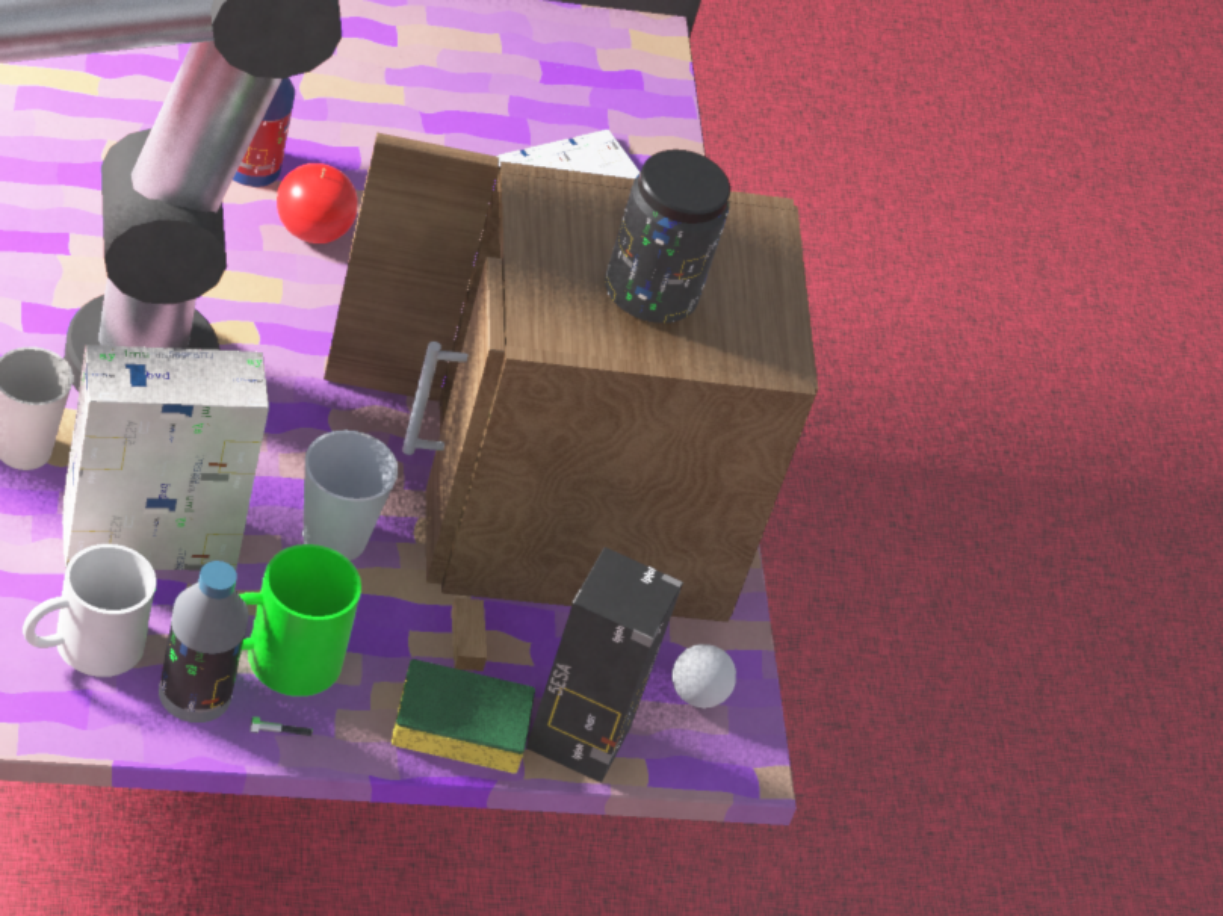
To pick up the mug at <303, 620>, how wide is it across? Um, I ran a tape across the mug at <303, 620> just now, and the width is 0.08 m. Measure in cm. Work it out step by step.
Physical size ≈ 8.0 cm (from the question)
Answer: 8.0 cm
